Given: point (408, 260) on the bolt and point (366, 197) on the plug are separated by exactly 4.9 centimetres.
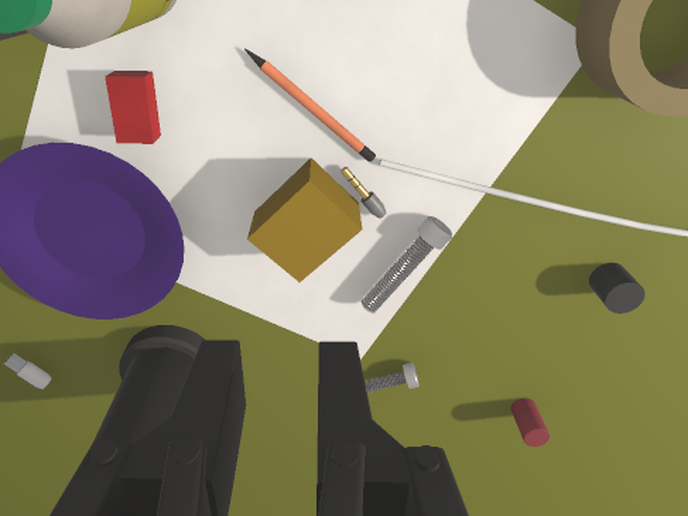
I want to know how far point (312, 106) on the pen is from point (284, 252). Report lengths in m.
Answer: It comes to 0.082 m.
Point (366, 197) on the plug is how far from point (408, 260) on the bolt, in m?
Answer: You said it's 0.049 m.
